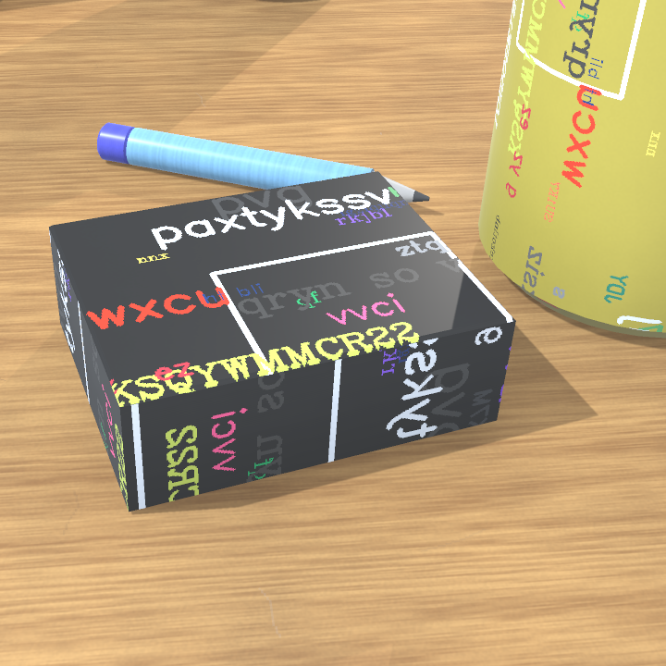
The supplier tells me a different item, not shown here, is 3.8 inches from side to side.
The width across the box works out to 3.6 inches.
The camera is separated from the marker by 12.7 inches.
